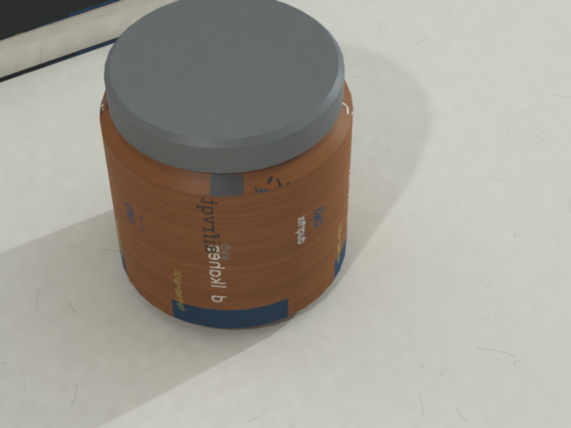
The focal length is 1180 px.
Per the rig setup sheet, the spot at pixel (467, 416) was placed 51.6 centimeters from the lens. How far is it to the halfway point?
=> 25.8 centimeters
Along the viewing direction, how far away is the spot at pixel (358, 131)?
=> 64.3 centimeters
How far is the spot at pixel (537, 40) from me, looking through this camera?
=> 69.7 centimeters
